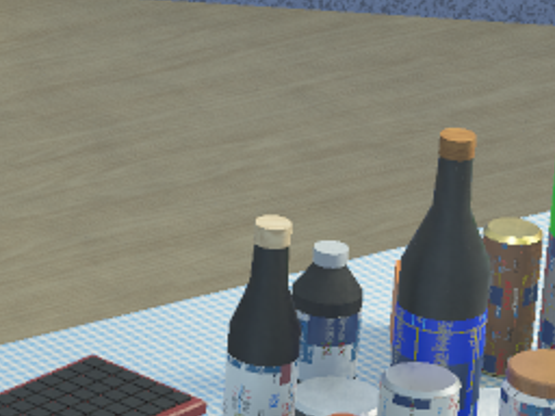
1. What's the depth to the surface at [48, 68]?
7.45 meters
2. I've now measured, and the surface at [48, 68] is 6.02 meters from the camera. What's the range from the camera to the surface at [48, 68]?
6.02 meters
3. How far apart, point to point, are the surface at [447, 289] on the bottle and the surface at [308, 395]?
0.16 meters
